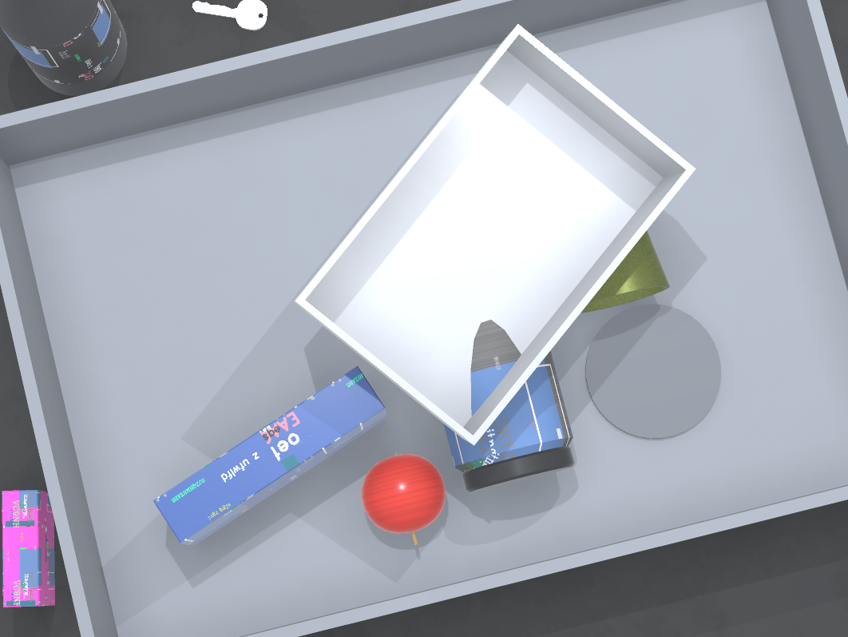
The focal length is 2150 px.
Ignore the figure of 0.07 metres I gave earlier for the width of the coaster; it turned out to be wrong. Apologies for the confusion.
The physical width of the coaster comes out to 0.1 metres.
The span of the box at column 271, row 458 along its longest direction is 0.17 metres.
